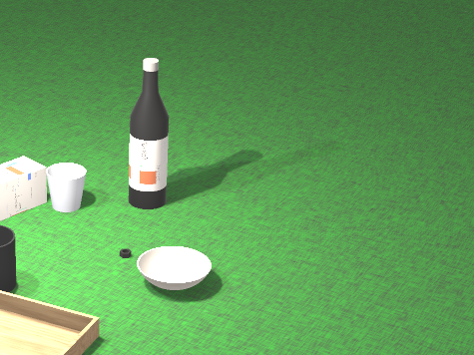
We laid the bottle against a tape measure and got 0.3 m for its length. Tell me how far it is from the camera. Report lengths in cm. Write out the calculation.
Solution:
Real size ≈ 30.0 cm (from the question)
Endpoints: (147, 209), (150, 58)
Size in pixels = √((150 - 147)² + (209 - 58)²) = 151 px
Focal length ≈ 1310 px
Depth = focal length · real size / size in pixels = 1310 · 30.0 / 151 = 260.3 cm
